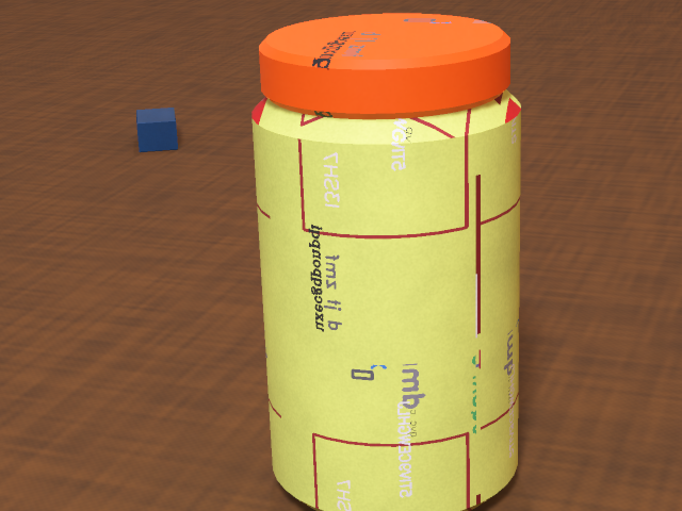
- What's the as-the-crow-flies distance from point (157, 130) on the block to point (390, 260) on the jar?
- 42.7 centimetres or so.
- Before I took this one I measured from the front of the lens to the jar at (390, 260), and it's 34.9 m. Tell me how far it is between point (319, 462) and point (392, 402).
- Looks like 3 centimetres.
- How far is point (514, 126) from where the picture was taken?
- 35.9 centimetres or so.
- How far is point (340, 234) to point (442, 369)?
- 4.6 centimetres or so.
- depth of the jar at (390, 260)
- About 34.9 centimetres, going by the photo. Is 34.9 m a typo?
